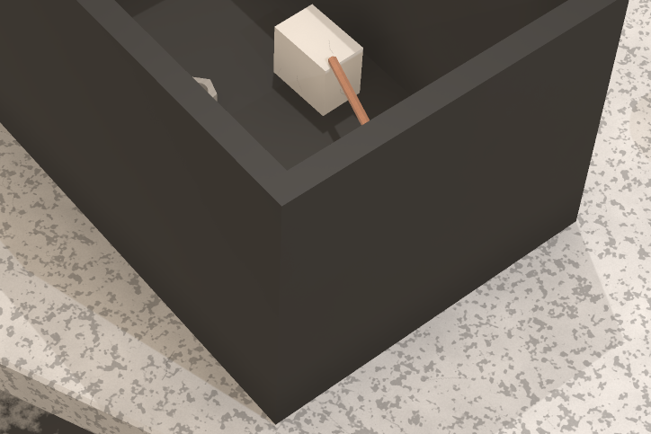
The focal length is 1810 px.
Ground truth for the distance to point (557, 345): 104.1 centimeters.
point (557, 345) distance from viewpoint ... 104.1 centimeters
